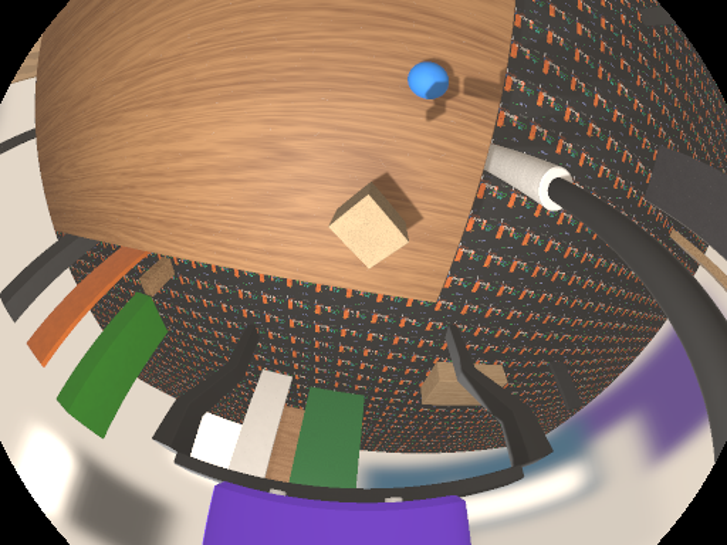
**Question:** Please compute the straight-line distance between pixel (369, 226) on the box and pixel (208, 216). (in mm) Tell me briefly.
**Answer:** approx 366 mm

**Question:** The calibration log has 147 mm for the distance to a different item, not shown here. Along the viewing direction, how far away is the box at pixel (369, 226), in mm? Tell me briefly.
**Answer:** Somewhere near 367 mm.

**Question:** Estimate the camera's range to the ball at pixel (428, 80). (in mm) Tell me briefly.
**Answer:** 258 mm from the camera.

